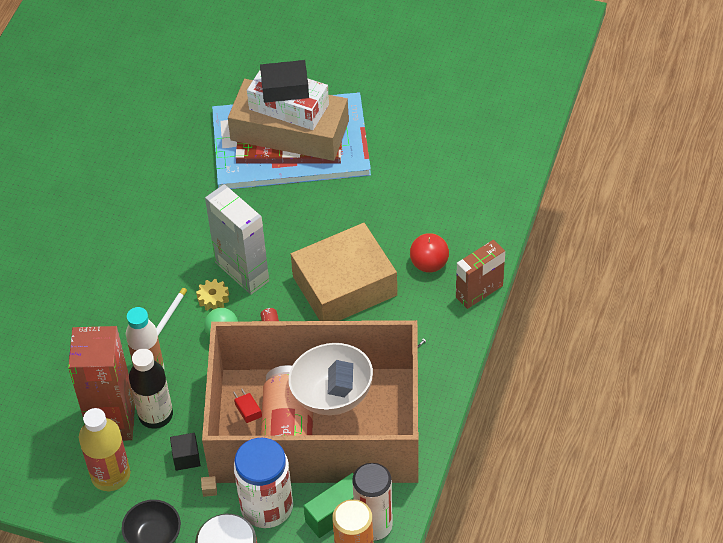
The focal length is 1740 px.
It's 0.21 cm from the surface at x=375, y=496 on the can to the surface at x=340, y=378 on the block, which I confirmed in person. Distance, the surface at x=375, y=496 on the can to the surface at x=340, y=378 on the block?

About 0.21 m, going by the photo. Is 0.21 cm a typo?

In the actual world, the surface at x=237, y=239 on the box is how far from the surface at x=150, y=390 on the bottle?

0.28 m

